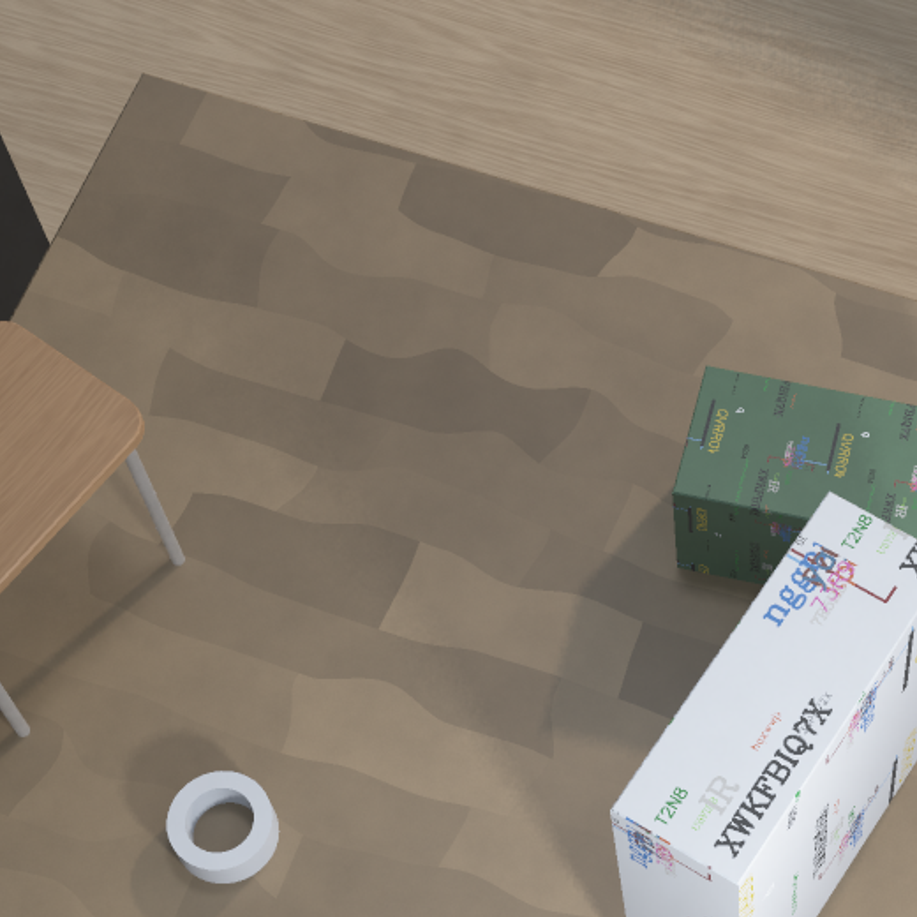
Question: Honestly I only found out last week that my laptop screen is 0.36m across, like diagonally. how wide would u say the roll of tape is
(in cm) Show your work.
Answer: Depth ~ 121.8 cm
Edges: (174, 851), (271, 803)
Apparent span = sqrt((271 - 174)**2 + (851 - 803)**2) = 108 px
Focal length ~ 2630 px
Real span = depth * apparent span / focal length = 121.8 * 108 / 2630 = 5.0 cm
